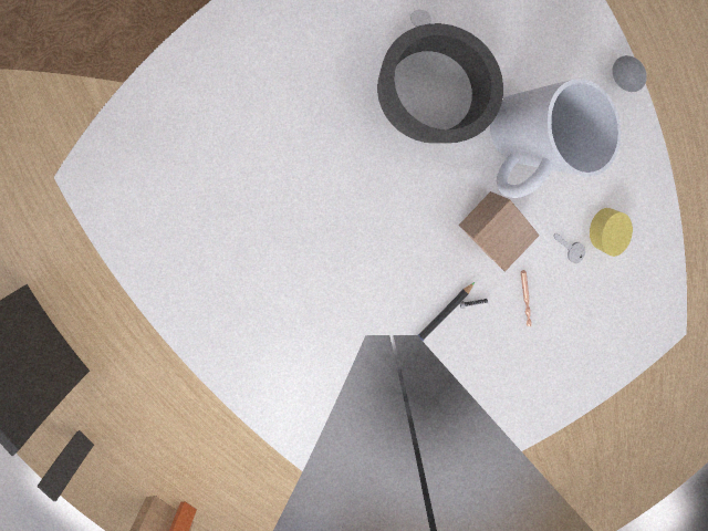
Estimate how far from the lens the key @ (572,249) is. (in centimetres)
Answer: 30.6 cm
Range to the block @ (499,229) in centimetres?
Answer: 25.9 cm
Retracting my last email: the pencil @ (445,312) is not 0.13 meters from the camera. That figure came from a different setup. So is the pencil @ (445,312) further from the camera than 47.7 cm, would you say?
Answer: No
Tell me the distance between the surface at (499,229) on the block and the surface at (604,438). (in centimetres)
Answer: 195.2 cm
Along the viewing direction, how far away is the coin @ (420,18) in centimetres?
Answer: 23.5 cm
